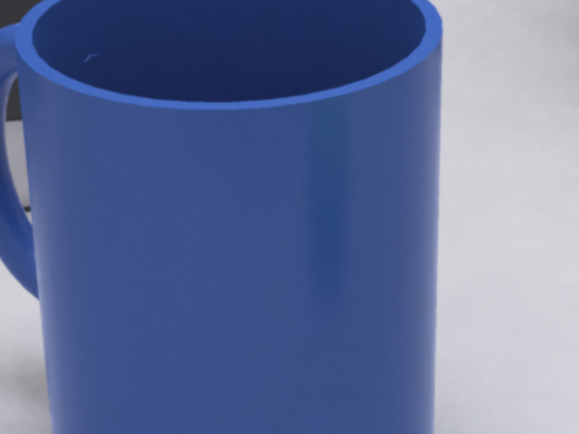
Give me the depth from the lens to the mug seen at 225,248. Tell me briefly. 30.7 cm or so.
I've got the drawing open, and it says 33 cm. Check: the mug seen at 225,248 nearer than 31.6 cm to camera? no
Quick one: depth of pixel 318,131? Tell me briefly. Depth: 32.3 cm.
